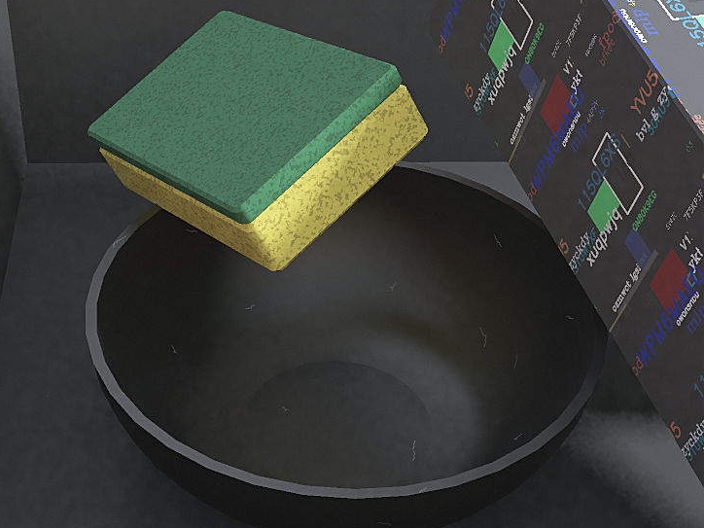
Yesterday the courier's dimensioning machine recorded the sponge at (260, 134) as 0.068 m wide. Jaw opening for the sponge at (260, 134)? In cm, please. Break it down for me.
Physical span = 6.8 cm, as given
So the width is 6.8 cm.
